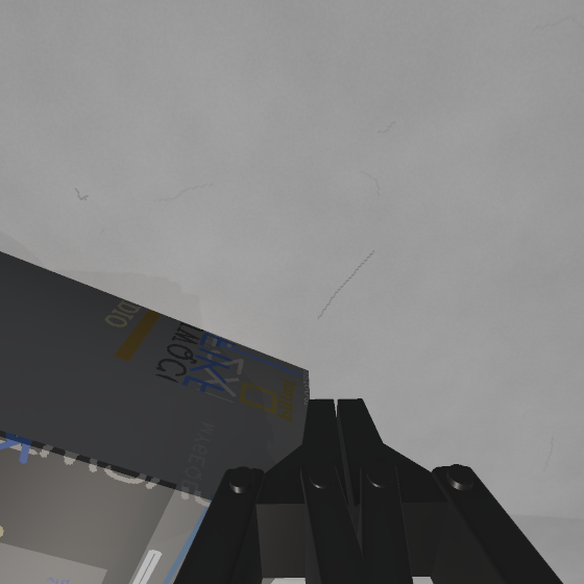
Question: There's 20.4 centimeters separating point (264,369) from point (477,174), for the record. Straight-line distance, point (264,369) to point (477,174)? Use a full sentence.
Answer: Measured point to point, point (264,369) and point (477,174) are 20.4 centimeters apart.

